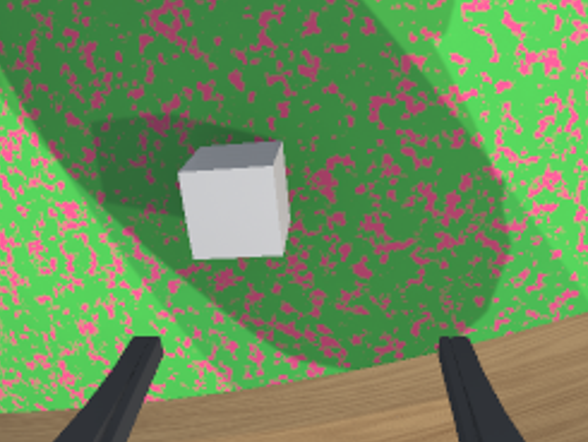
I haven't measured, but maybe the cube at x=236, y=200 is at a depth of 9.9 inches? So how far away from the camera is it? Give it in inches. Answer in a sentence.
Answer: It's about 7.2 inches away.
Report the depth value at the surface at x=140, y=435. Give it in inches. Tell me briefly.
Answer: Roughly 48.4 inches from the viewpoint.
